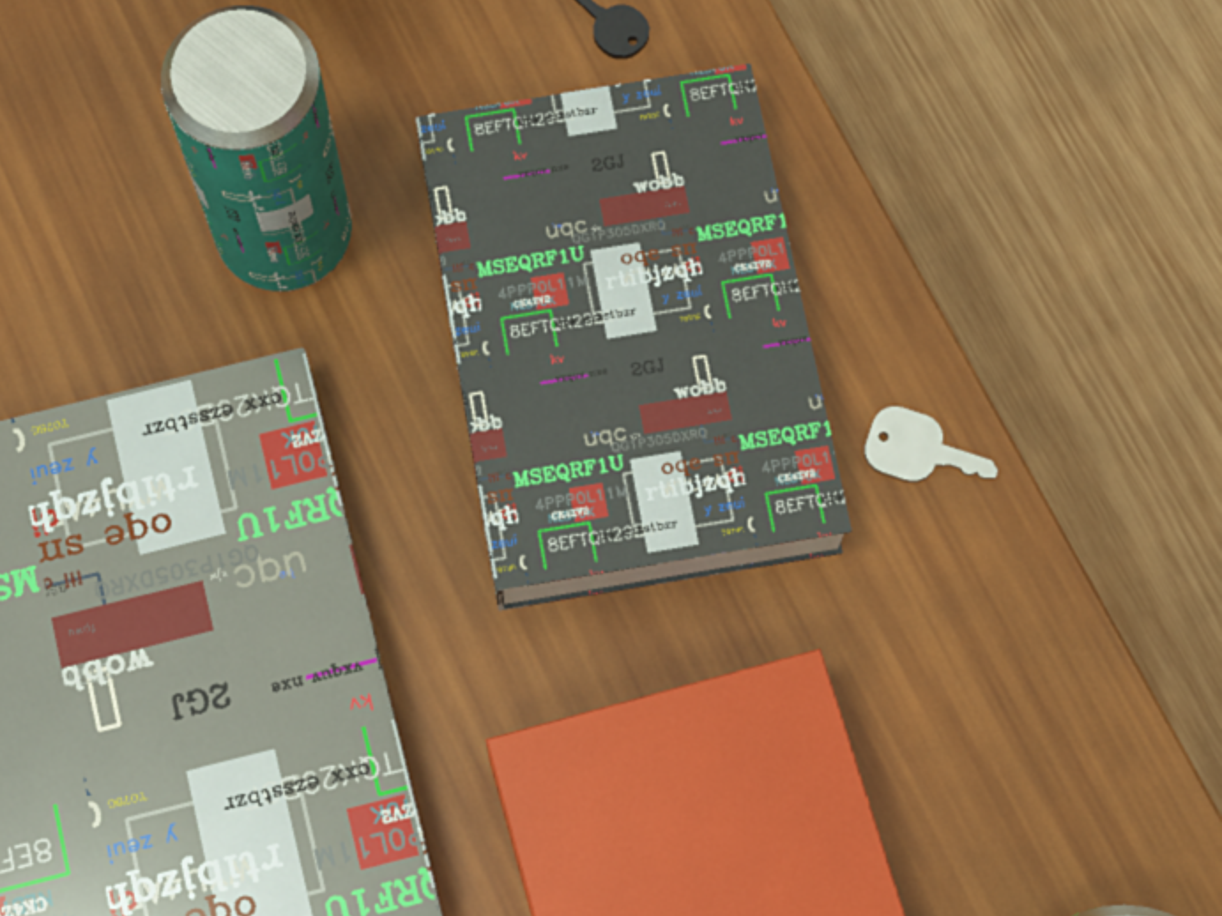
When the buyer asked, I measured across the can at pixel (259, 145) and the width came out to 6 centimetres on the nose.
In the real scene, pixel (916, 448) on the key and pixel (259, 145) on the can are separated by 32 centimetres, point to point.
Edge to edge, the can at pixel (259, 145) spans 6 centimetres.
